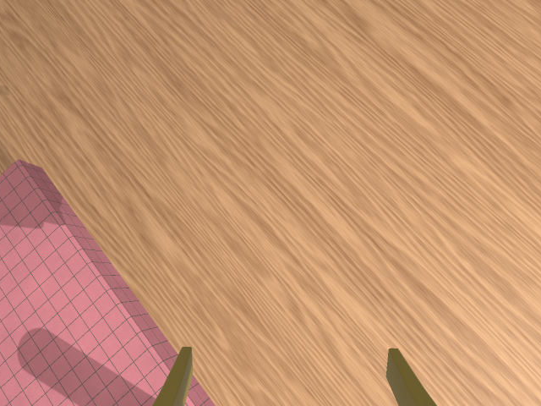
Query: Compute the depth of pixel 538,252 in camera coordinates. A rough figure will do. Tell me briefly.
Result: Its depth is about 36 in.
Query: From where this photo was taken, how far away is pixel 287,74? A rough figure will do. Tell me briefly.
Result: Looks like 43 in.
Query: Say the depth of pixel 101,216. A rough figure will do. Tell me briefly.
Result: I'd say 44 in.
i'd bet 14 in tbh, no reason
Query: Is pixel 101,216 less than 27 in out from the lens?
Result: no
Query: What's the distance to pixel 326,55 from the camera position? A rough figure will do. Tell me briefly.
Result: The camera is 43 in from pixel 326,55.
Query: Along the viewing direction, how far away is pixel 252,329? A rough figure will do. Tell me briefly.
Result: About 39 in from the camera.
